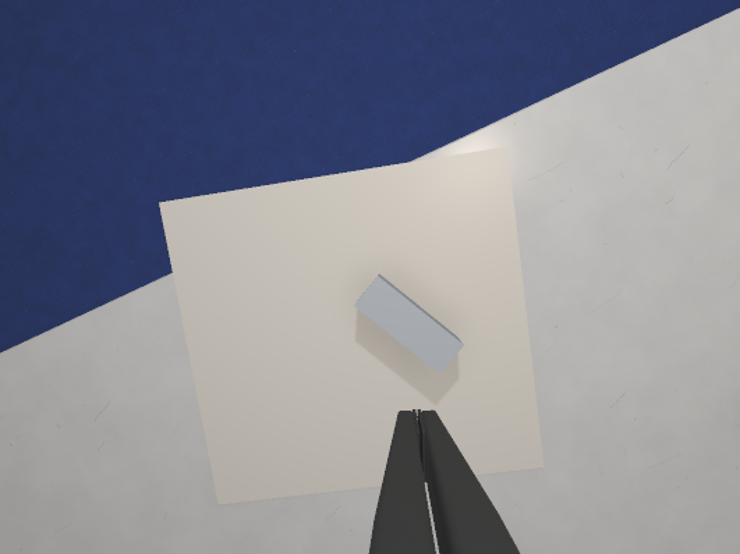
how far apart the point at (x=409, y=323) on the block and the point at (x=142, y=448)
around 37 centimetres

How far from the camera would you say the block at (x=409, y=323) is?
around 37 centimetres

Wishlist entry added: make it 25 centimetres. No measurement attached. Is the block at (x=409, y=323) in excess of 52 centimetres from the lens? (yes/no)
no

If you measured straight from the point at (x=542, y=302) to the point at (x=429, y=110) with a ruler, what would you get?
around 104 centimetres

